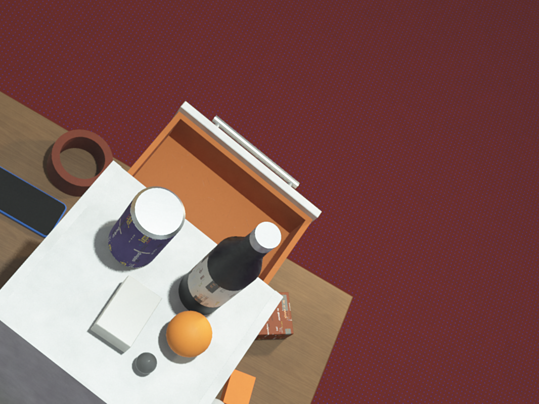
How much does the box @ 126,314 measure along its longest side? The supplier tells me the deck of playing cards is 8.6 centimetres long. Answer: 8 centimetres
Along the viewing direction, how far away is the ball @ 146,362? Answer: 115.3 centimetres
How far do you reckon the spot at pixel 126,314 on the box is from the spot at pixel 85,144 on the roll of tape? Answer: 54.8 centimetres
